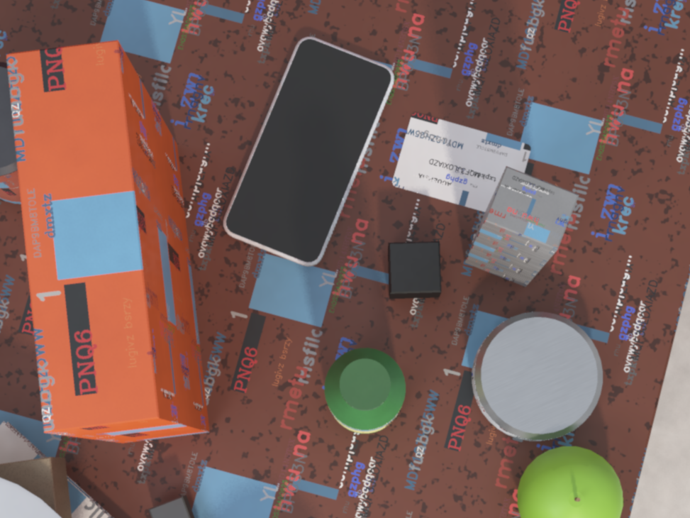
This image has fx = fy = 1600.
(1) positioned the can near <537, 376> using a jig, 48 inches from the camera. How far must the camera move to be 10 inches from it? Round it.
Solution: 38 inches
